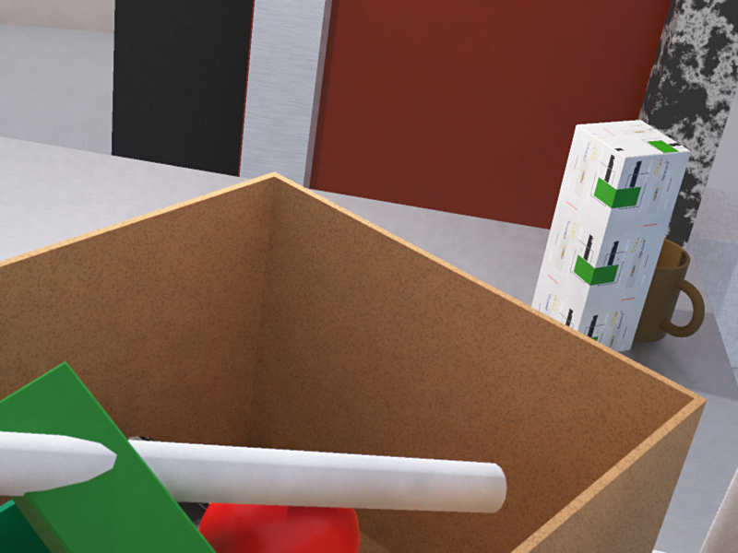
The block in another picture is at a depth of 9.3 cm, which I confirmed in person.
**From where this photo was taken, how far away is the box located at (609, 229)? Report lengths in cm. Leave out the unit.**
89.5

